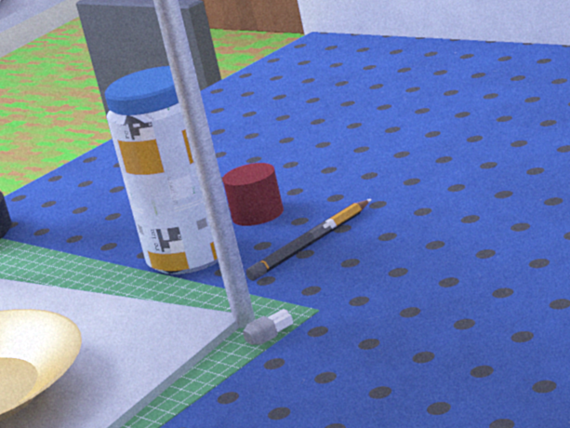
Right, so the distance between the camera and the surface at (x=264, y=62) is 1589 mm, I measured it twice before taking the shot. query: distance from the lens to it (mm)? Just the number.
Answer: 1589
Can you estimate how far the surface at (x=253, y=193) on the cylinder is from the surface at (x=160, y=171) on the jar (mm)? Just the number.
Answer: 113
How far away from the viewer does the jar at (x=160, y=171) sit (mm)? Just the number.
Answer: 1086
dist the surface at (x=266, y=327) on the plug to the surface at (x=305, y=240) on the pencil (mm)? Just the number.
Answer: 145
